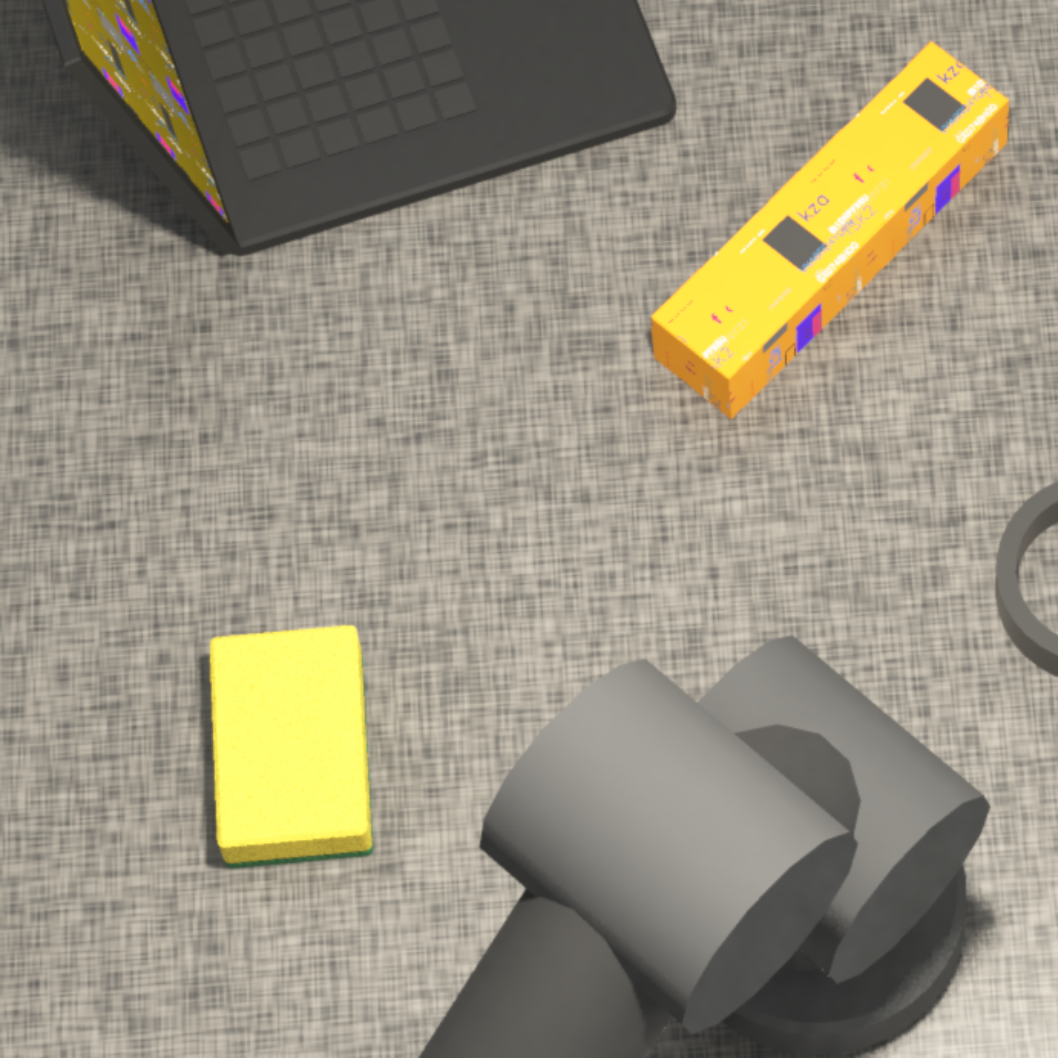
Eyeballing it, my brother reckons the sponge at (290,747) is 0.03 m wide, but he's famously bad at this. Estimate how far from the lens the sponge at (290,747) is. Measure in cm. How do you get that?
Physical size ~ 6.6 cm
Opposite edges: (215, 751), (367, 743)
Size in the image = sqrt((367 - 215)**2 + (751 - 743)**2) = 152 px
Focal length ~ 4530 px
Distance from the camera = focal length * physical size / size in the image = 4530 * 6.6 / 152 = 196.7 cm
